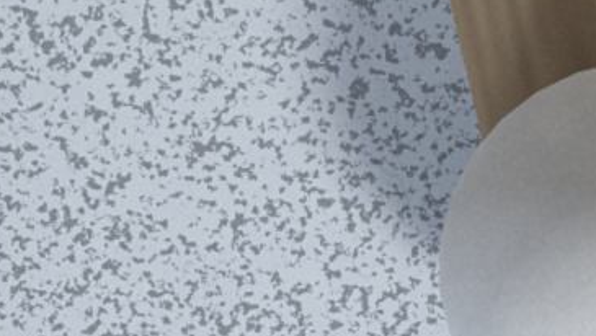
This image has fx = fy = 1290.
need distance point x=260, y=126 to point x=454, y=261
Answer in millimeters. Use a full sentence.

Measured point to point, point x=260, y=126 and point x=454, y=261 are 43 mm apart.

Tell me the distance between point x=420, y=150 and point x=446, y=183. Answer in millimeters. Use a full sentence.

Between point x=420, y=150 and point x=446, y=183, the distance is 7 mm.

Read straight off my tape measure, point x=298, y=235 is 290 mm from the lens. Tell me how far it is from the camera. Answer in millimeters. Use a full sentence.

The distance from the camera to point x=298, y=235 is 290 mm.

